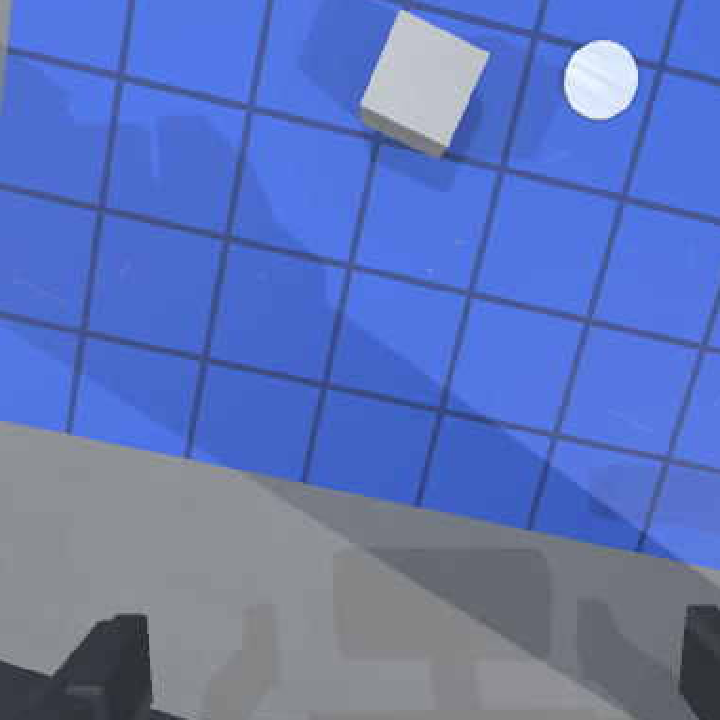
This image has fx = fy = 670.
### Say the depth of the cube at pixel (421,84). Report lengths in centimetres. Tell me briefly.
The depth is 20.3 cm.

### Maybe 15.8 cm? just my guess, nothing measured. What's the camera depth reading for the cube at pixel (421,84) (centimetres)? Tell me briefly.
The camera is 20.3 cm from the cube at pixel (421,84).

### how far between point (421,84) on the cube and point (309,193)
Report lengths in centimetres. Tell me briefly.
Estimated: 5.6 cm.

